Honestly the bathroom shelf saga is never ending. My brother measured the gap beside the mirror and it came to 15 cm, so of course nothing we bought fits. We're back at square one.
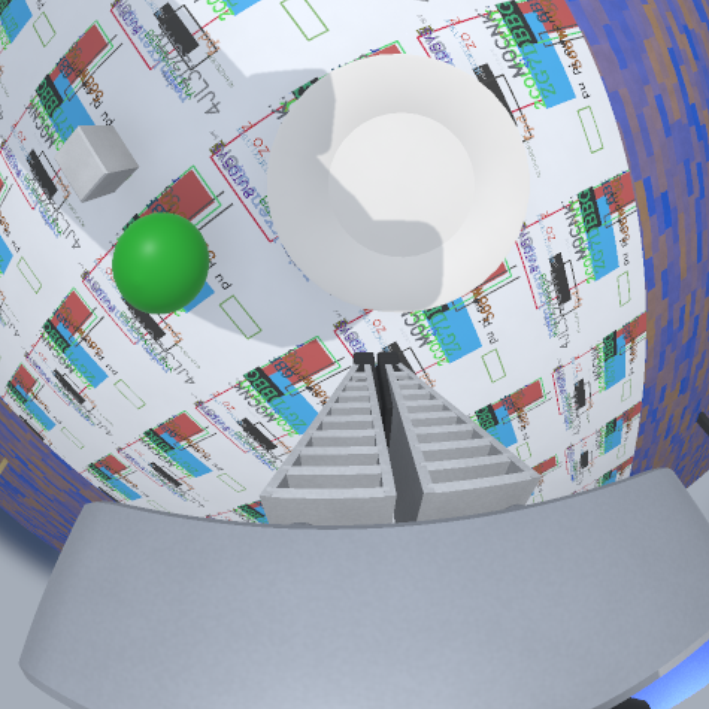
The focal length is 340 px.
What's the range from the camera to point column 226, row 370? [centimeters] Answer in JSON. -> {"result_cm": 28.4}
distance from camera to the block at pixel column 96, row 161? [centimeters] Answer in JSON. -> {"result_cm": 14.3}
